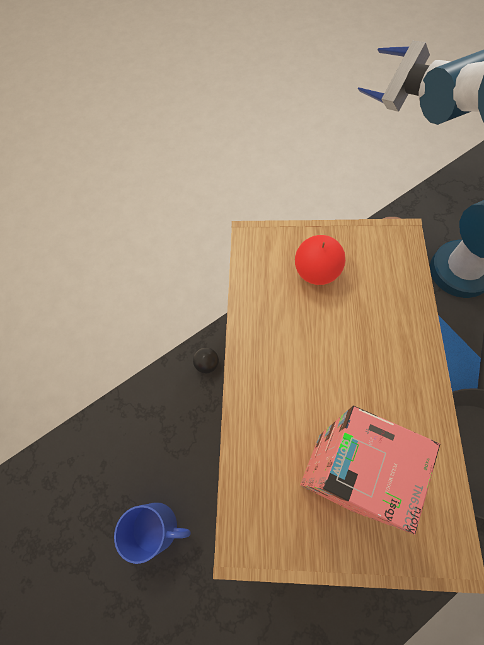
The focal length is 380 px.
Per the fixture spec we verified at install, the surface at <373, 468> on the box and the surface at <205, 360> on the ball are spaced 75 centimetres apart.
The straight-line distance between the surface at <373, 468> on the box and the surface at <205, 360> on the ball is 75 centimetres.
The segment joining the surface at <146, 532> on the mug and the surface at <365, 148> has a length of 290 centimetres.
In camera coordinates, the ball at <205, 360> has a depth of 107 centimetres.
